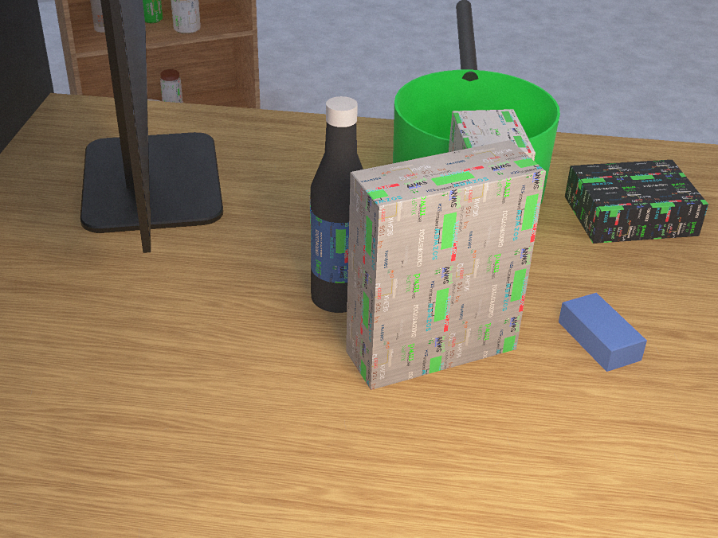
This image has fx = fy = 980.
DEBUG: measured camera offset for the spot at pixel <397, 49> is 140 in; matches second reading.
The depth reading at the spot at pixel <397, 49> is 140 in.
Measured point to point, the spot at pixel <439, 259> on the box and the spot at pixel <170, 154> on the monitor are 21 in apart.
